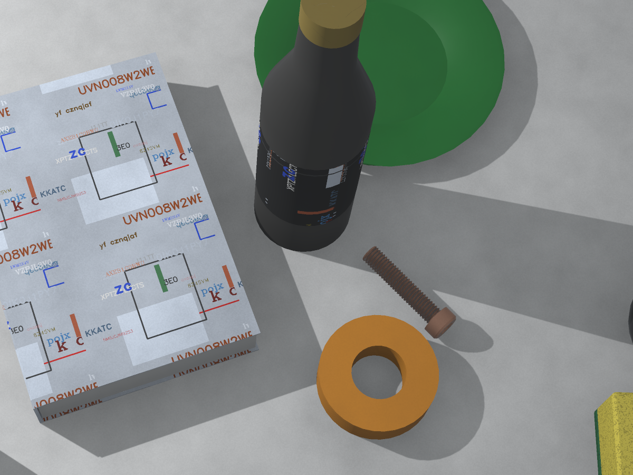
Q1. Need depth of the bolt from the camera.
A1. 773 mm

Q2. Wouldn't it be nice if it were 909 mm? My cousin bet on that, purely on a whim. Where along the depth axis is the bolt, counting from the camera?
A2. 773 mm

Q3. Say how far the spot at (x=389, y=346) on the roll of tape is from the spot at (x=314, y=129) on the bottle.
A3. 159 mm

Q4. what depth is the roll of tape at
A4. 754 mm

